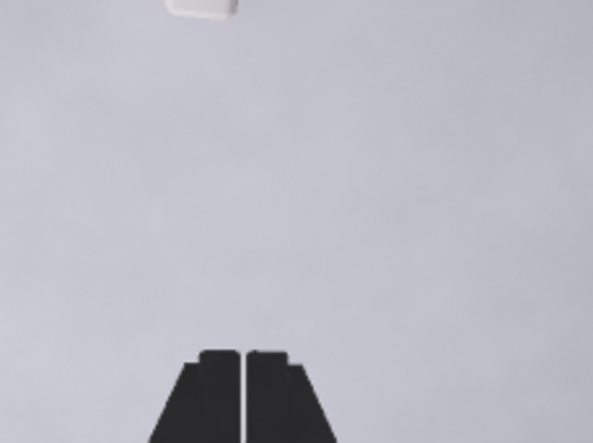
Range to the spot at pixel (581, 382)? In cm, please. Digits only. 40.4
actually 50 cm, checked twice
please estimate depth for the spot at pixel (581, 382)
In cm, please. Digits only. 50
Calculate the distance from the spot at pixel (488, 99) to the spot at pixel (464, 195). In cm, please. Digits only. 4.7
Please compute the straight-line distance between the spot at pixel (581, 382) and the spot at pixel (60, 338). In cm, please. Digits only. 27
